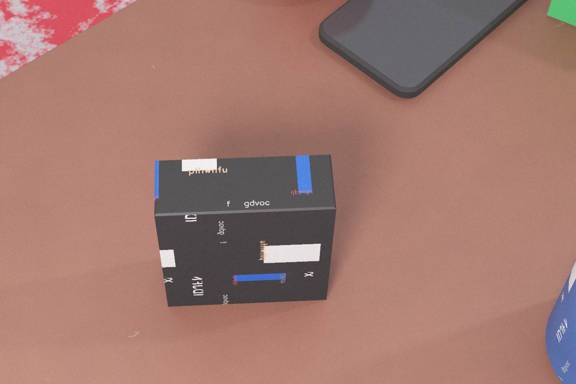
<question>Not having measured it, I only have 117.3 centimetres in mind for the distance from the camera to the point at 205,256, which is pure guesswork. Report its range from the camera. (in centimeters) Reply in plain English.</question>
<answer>Seen from the camera, the point at 205,256 lies at a depth of 46.1 cm.</answer>
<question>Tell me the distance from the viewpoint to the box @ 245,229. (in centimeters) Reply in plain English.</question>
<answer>Measured from the camera, the box @ 245,229 is 44.4 cm away.</answer>
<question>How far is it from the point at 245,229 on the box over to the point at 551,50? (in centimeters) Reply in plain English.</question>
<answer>From the point at 245,229 on the box to the point at 551,50 it is 24.2 cm.</answer>
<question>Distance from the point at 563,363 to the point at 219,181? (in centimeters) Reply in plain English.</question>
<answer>The point at 219,181 and the point at 563,363 are 17.1 cm apart.</answer>
